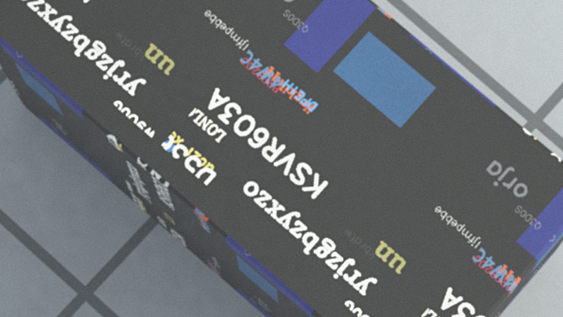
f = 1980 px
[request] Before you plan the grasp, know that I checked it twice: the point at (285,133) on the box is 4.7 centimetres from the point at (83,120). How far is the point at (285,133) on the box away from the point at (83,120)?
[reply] 4.7 centimetres
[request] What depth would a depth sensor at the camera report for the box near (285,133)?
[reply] 43.9 centimetres
